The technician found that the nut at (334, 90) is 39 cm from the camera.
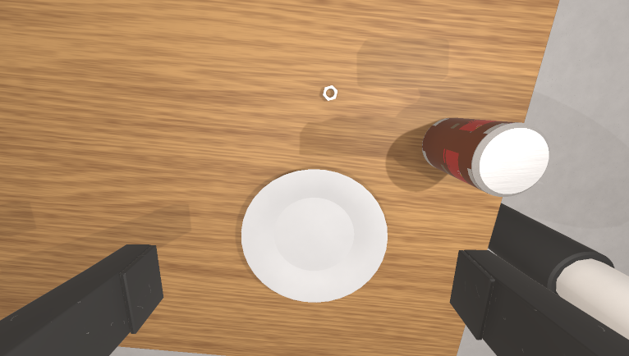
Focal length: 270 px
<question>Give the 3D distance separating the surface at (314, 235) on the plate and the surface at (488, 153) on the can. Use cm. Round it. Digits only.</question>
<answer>27</answer>
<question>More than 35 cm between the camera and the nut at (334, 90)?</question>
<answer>Yes.</answer>
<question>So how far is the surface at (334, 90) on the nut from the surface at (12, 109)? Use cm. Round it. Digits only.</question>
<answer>48</answer>
